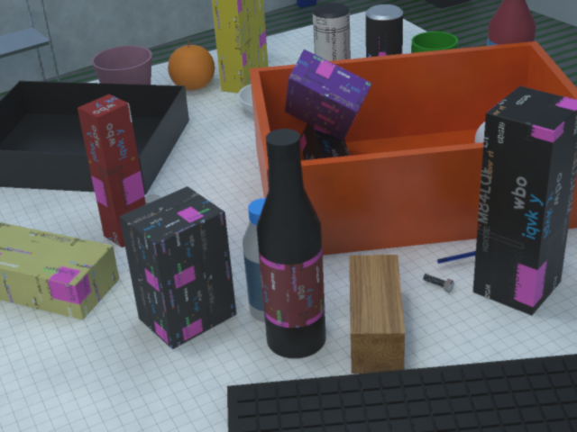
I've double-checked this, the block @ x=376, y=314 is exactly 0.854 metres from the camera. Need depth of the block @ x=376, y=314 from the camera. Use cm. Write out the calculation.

Distance from the camera ≈ 85.4 cm (given)
There's nothing to calculate: the depth is 85.4 cm.
